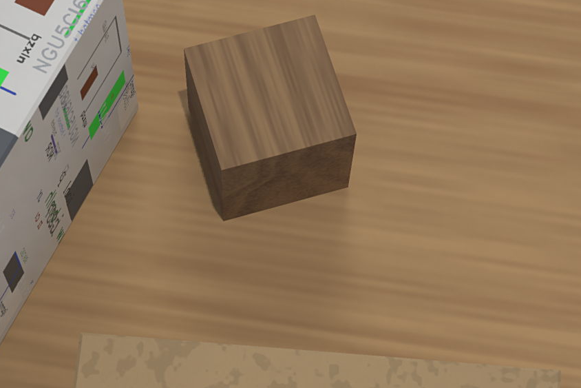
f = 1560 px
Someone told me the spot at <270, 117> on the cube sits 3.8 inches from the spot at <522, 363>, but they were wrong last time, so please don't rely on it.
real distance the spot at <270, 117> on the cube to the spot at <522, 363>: 3.4 inches
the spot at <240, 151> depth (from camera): 14.4 inches
